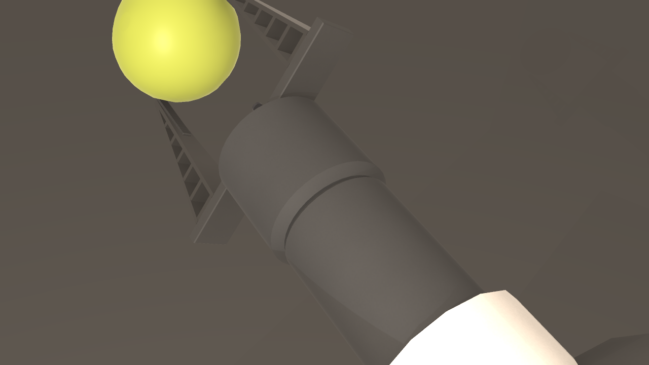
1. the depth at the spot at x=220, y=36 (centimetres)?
approx. 39 cm
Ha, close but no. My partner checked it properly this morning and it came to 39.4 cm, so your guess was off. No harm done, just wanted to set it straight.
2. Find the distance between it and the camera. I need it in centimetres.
39.4 cm
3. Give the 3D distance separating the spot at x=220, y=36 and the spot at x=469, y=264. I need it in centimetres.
approx. 141.8 cm
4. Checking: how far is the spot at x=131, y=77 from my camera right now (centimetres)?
approx. 40.3 cm
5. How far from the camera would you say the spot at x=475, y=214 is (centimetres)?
approx. 187.5 cm
